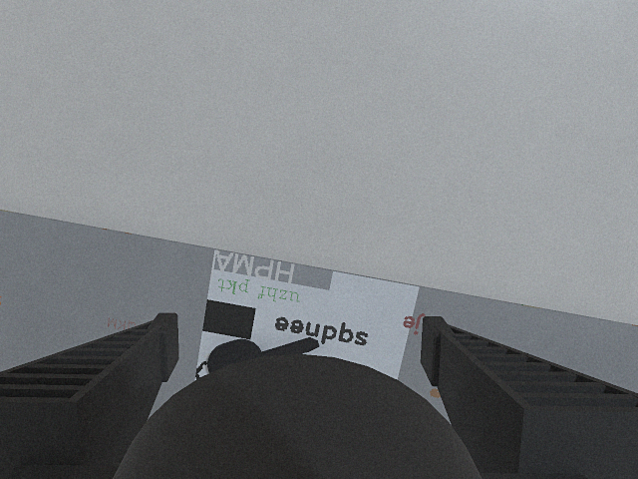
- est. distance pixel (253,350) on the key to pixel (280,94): 0.12 meters
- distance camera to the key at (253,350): 0.275 meters
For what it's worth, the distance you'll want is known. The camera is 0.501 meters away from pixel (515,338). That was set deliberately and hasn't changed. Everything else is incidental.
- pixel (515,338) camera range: 0.501 meters
